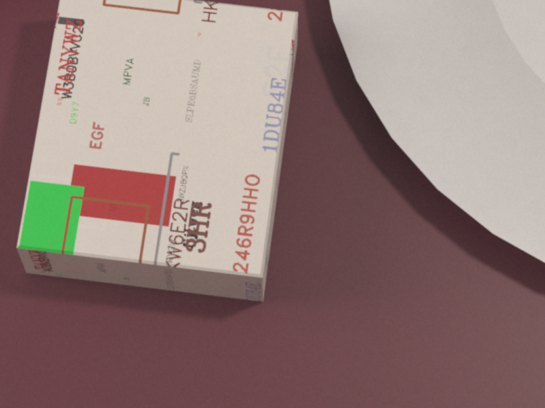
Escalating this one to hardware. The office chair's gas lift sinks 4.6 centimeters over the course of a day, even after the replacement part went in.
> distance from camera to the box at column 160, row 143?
~63.9 centimeters
